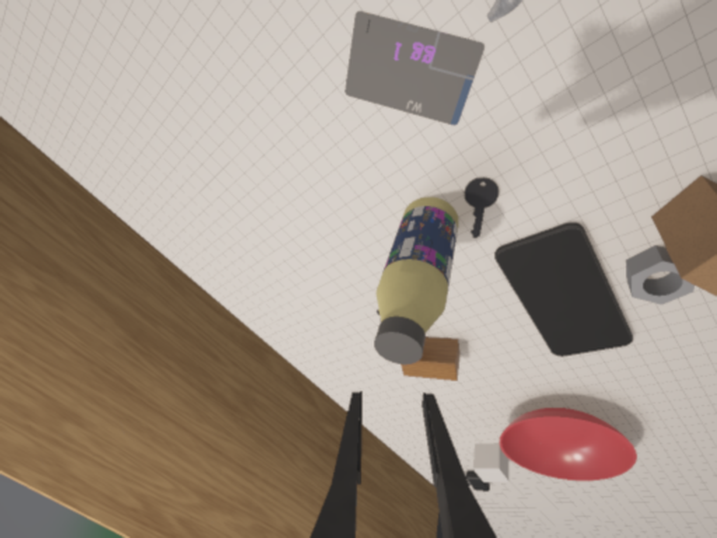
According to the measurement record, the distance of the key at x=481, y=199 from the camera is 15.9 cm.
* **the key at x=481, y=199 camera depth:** 15.9 cm
